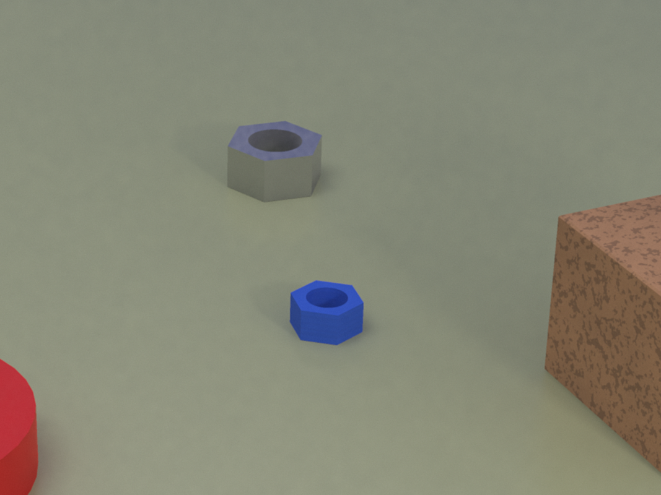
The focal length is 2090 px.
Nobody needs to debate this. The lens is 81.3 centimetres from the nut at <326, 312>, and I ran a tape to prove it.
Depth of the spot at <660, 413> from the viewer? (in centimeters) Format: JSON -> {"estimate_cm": 73.7}
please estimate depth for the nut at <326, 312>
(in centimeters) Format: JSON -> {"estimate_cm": 81.3}
